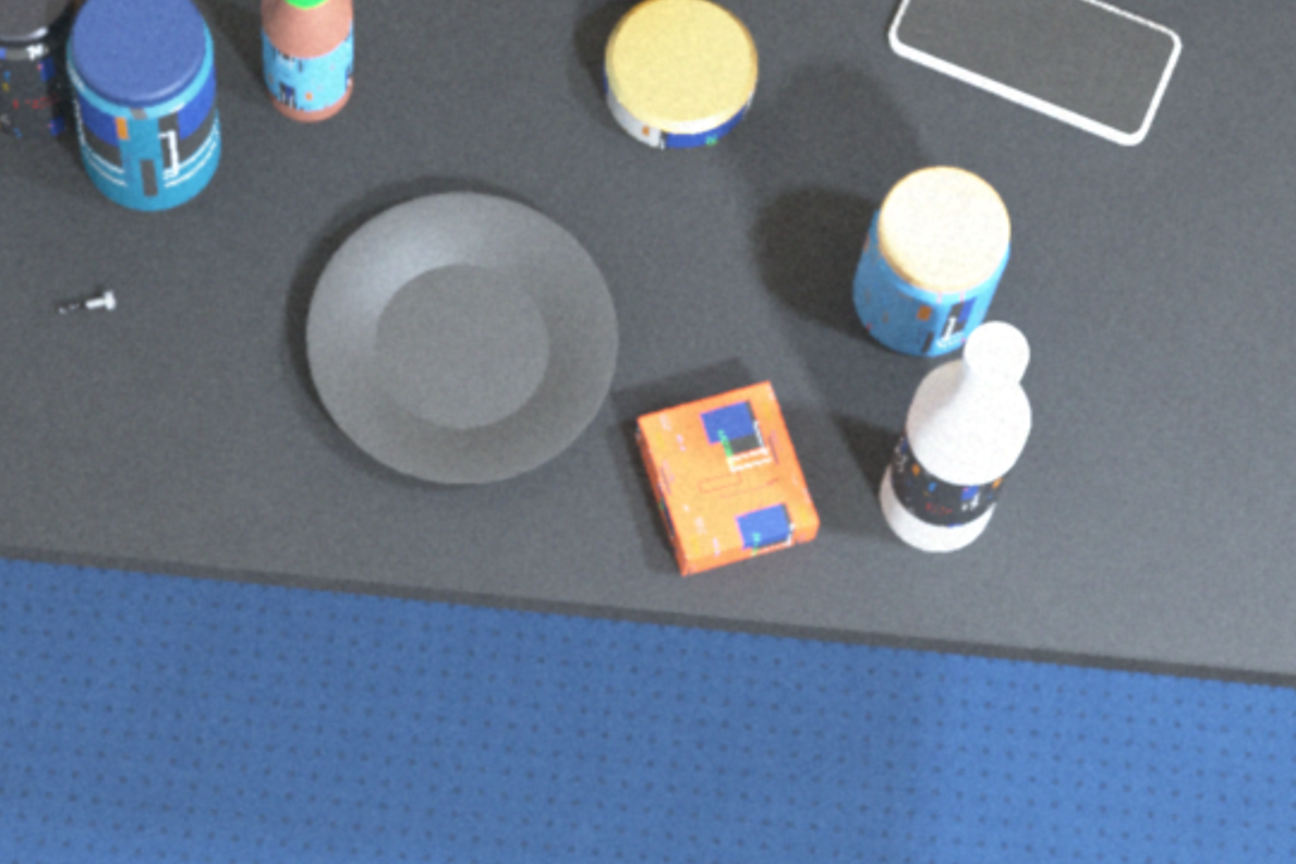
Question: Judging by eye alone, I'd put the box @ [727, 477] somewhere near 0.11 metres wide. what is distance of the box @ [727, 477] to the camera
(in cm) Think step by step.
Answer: Actual span ~ 7.7 cm
Edges: (660, 499), (794, 455)
Apparent span = sqrt((794 - 660)**2 + (499 - 455)**2) = 141 px
Focal length ~ 4070 px
Distance = focal length * actual span / apparent span = 4070 * 7.7 / 141 = 222.3 cm
